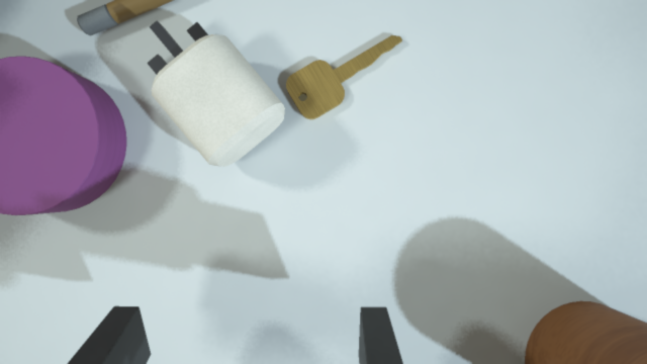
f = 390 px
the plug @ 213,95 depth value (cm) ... 14.4
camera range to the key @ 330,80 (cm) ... 17.3
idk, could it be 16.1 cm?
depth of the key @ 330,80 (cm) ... 17.3
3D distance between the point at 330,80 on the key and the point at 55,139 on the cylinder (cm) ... 11.4
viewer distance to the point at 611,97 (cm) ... 17.7
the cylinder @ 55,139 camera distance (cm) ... 15.4
